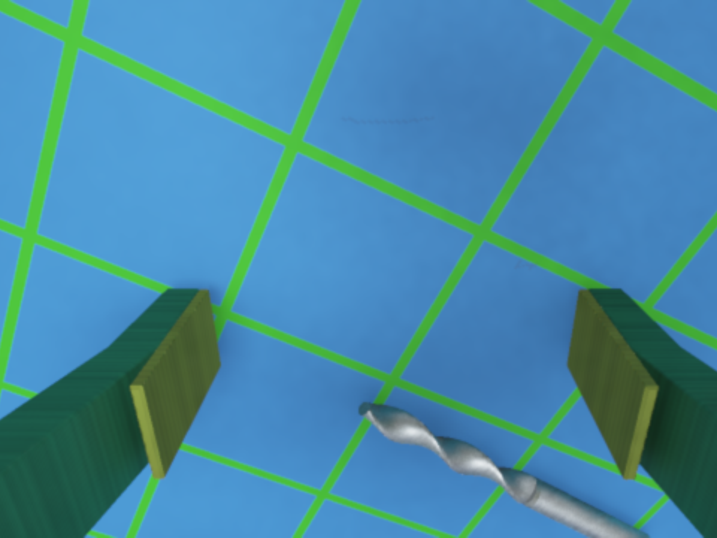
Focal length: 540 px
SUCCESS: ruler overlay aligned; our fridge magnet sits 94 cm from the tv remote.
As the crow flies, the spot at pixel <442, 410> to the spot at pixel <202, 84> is 10 cm.
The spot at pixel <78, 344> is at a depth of 14 cm.
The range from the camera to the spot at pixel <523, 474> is 15 cm.
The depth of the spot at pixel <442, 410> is 14 cm.
